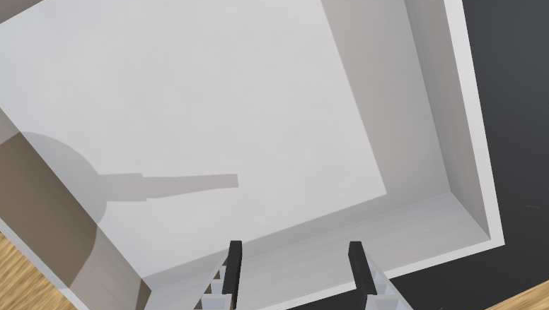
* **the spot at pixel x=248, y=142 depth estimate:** 207 mm.
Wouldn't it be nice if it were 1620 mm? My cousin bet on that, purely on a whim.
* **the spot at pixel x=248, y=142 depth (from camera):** 207 mm.
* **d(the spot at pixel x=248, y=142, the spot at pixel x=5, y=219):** 132 mm.
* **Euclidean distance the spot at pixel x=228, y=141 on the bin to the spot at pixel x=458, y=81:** 124 mm.
